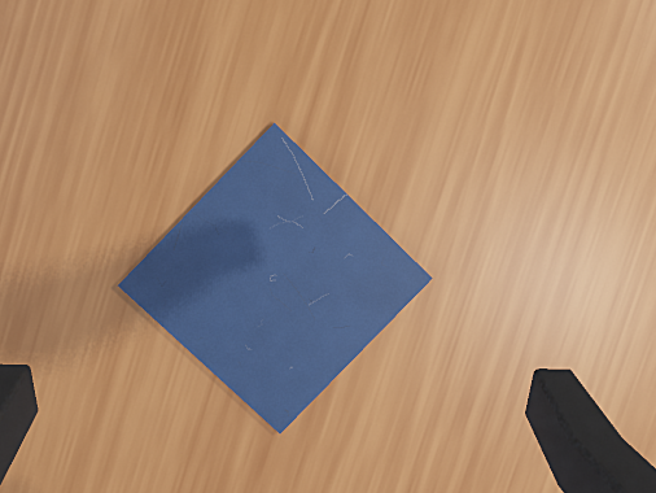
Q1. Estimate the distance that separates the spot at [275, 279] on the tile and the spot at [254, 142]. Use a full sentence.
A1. Going straight from the spot at [275, 279] on the tile to the spot at [254, 142] covers 4.6 cm.

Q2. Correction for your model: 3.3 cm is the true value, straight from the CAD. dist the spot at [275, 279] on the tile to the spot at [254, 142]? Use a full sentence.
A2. The straight-line distance between the spot at [275, 279] on the tile and the spot at [254, 142] is 3.3 cm.

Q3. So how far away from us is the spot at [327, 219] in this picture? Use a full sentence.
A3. The spot at [327, 219] is at a depth of 16.2 cm.

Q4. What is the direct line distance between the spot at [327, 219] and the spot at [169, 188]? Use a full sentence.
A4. A straight line from the spot at [327, 219] to the spot at [169, 188] would be 3.8 cm long.

